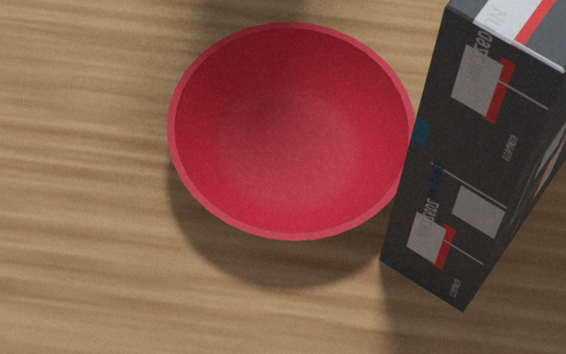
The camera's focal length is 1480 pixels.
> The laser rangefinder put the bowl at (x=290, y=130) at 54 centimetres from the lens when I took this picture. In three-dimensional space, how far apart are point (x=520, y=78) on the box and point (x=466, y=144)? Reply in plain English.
It comes to 4.5 centimetres.
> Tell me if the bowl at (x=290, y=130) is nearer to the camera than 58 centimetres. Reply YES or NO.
YES
